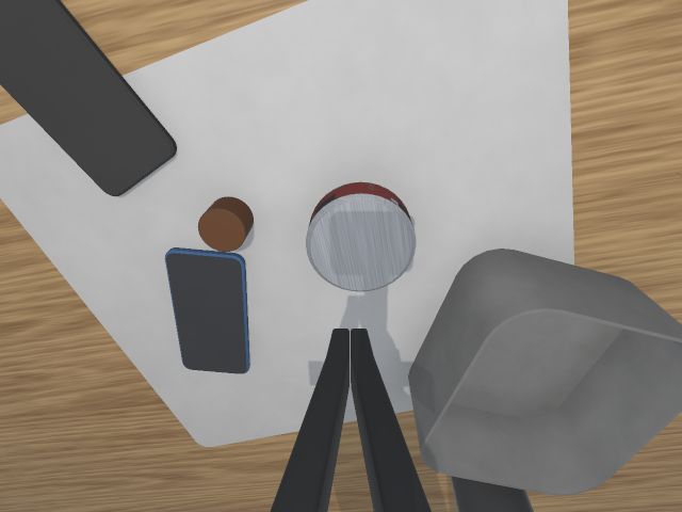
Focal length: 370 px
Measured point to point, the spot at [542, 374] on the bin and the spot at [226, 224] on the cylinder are 34.7 centimeters apart.
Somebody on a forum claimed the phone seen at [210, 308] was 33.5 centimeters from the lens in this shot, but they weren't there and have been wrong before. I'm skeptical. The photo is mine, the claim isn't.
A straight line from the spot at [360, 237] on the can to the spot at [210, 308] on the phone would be 16.8 centimeters long.
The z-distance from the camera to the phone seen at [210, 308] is 34.8 centimeters.
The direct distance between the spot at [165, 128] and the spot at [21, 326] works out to 27.9 centimeters.
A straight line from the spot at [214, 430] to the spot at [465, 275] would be 35.2 centimeters long.
